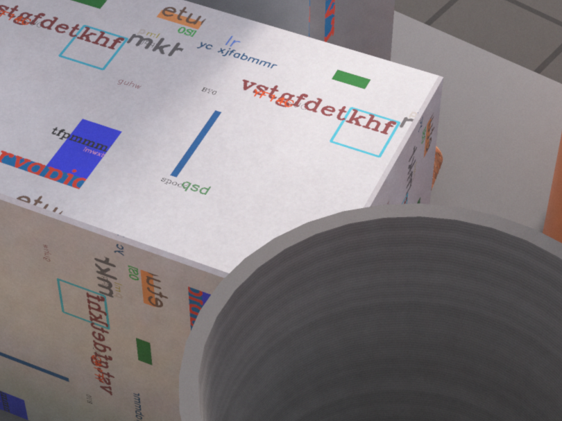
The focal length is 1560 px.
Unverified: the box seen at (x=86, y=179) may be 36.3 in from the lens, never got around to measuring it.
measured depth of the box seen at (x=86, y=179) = 11.9 in
